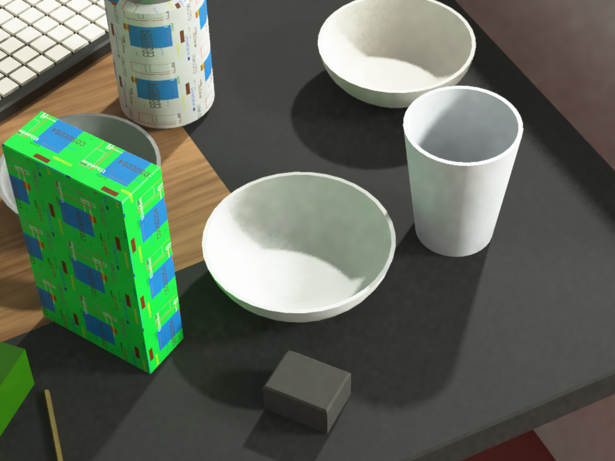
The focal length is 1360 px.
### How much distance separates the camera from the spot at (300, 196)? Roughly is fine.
about 40 in

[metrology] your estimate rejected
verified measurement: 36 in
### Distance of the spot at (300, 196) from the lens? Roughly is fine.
36 in

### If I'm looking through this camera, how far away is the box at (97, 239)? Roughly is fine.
about 30 in

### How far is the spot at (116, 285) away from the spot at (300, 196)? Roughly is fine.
about 7 in

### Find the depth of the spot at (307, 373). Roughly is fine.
about 32 in

